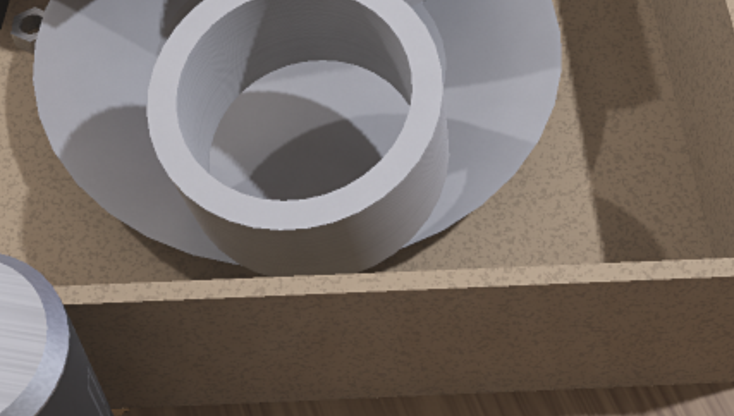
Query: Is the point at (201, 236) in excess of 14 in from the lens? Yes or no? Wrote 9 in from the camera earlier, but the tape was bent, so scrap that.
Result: yes
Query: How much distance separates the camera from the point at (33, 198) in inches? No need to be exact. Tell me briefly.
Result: Close to 18 in.
